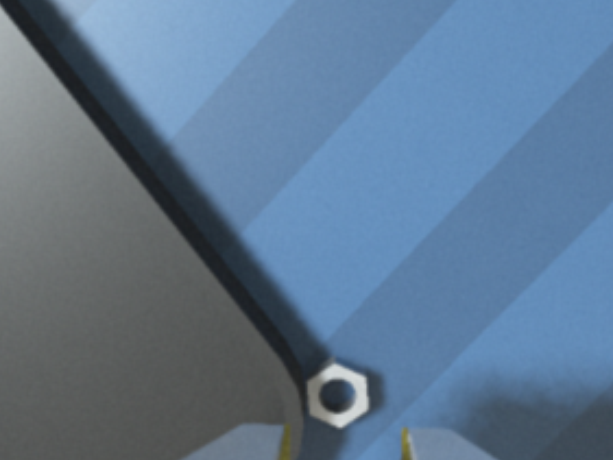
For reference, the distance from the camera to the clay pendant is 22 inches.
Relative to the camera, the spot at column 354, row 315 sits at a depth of 8.8 inches.
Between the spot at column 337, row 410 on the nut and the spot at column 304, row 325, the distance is 0.8 inches.
